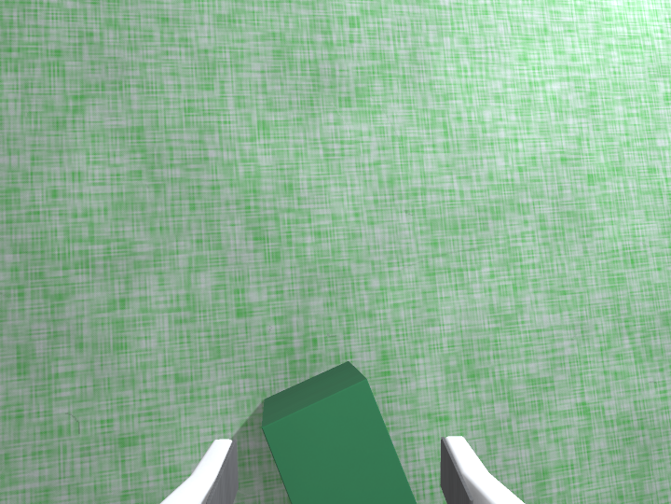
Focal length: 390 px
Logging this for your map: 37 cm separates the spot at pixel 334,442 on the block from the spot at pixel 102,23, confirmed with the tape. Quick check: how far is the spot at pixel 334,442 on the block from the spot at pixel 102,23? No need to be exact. The stated value is 37 cm.
